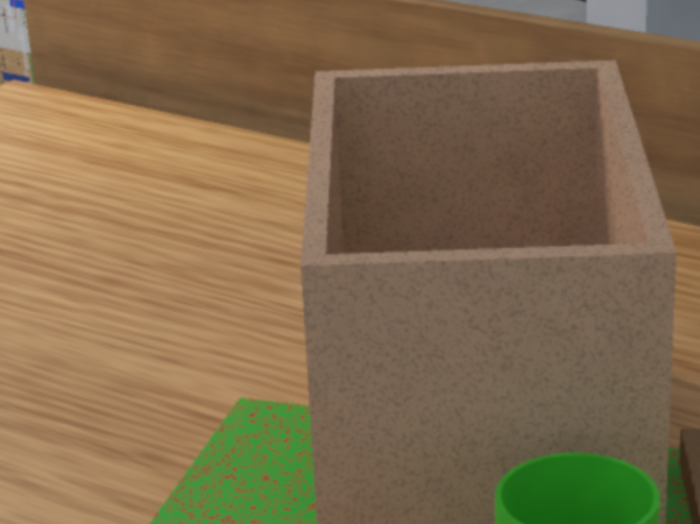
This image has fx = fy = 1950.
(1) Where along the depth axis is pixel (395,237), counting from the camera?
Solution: 1349 mm
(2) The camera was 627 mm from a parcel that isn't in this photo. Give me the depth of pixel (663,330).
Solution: 1056 mm
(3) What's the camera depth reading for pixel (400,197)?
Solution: 1337 mm
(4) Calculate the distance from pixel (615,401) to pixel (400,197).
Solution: 309 mm
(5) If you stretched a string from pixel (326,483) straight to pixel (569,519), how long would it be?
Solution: 139 mm
